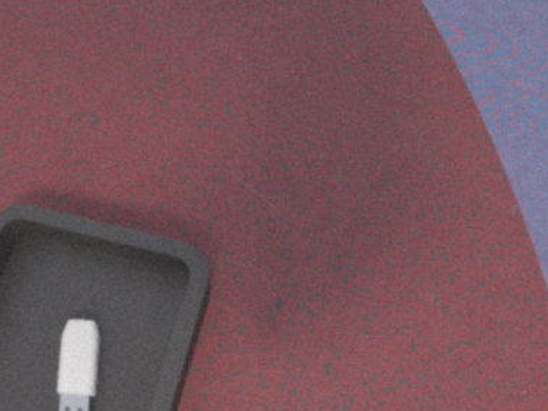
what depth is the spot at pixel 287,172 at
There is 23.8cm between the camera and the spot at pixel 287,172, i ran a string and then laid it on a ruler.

23.8cm

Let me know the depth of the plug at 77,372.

17.9cm

